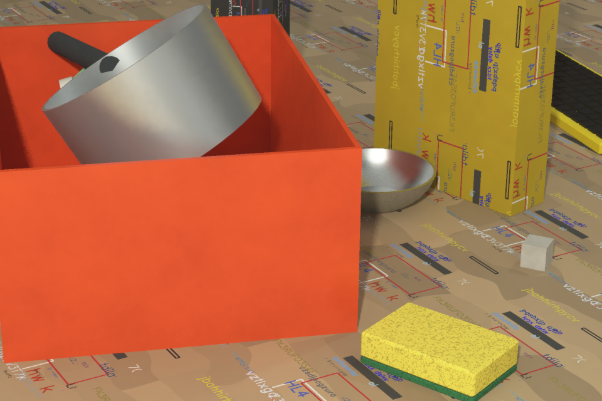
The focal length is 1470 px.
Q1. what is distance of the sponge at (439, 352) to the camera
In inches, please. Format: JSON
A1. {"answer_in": 46}

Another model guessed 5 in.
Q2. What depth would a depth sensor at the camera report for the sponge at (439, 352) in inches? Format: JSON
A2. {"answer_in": 46}

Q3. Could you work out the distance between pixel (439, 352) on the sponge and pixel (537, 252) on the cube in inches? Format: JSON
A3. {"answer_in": 9}

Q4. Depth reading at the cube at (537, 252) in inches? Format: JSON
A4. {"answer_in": 54}

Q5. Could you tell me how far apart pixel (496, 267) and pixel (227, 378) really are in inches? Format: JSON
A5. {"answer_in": 13}

